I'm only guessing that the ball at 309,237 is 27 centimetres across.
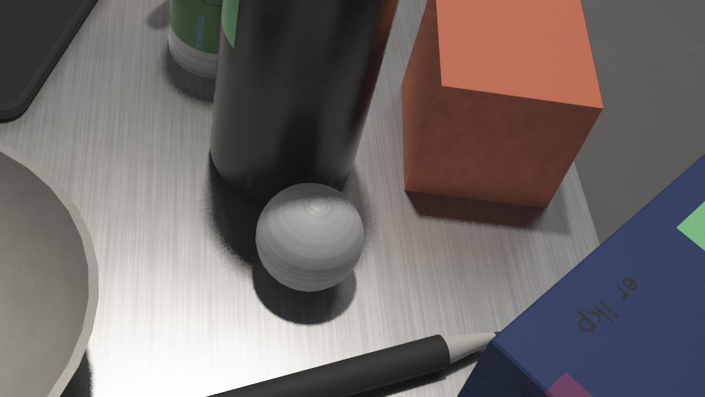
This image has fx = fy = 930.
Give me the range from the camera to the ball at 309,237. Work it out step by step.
Physical size ≈ 3.9 cm
Endpoints: (255, 237), (363, 237)
Size in the image = 363 - 255 = 108 px
Depth = focal length · physical size / size in the image = 930 · 3.9 / 108 = 33.6 cm
